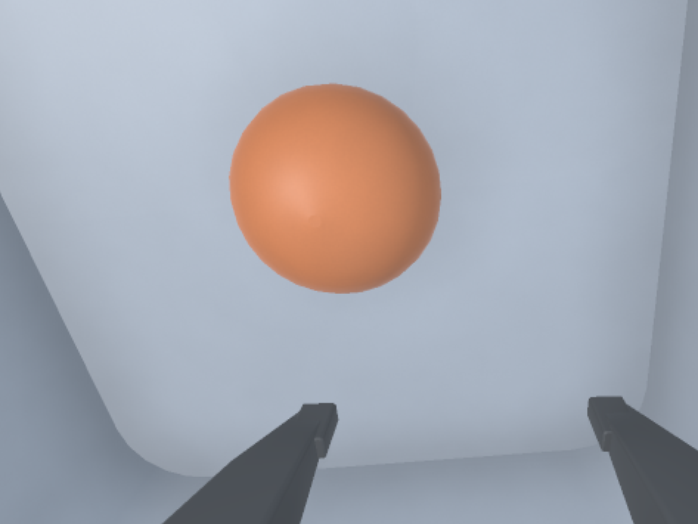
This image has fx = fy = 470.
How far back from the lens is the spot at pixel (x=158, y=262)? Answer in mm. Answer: Somewhere near 224mm.
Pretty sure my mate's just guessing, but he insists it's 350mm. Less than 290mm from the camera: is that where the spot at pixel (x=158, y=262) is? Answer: yes
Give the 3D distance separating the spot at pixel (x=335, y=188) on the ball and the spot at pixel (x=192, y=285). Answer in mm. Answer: Roughly 119mm.
